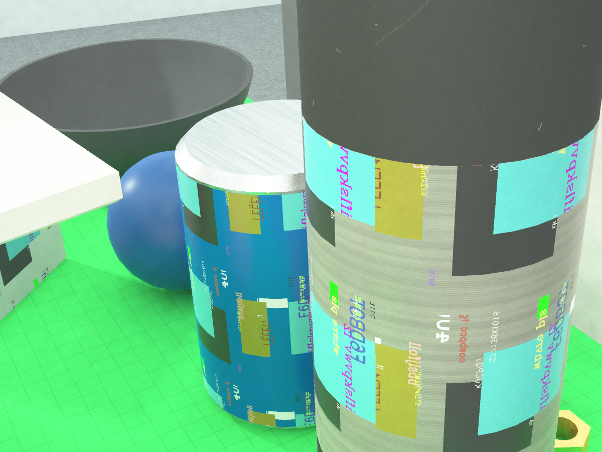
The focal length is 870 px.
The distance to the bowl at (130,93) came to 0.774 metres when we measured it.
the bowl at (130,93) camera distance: 0.774 metres.
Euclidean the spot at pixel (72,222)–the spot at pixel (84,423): 0.219 metres.
